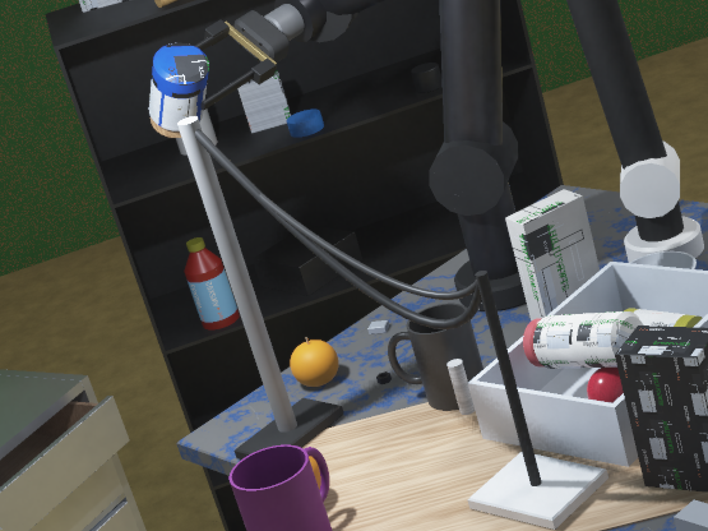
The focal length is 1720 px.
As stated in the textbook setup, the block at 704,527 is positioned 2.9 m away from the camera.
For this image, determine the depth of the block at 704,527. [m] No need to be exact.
2.9 m.
